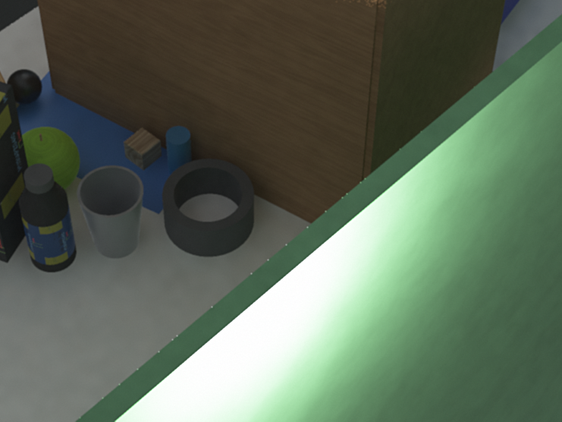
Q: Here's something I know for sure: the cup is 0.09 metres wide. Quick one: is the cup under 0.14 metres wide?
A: Yes
